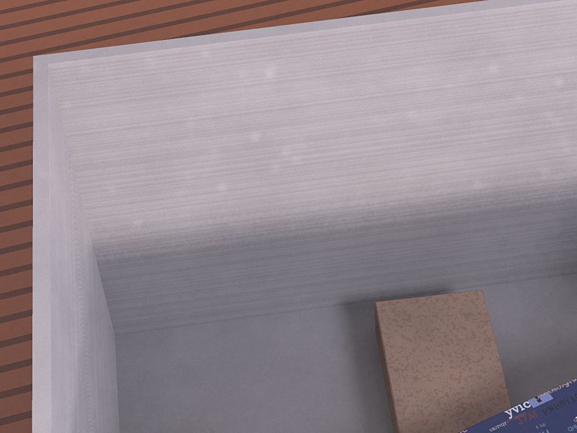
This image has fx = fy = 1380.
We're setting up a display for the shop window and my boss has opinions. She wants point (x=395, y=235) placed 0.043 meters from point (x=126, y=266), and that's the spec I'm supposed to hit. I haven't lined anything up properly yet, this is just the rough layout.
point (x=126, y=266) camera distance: 0.789 meters
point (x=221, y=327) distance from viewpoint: 0.833 meters
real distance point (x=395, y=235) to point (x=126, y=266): 0.156 meters
